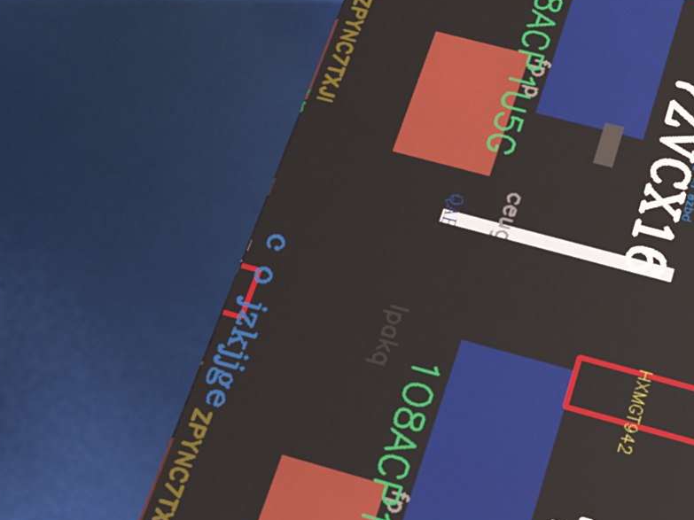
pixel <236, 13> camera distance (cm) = 44.2
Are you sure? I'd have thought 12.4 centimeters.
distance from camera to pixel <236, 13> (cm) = 44.2
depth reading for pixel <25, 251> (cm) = 41.6
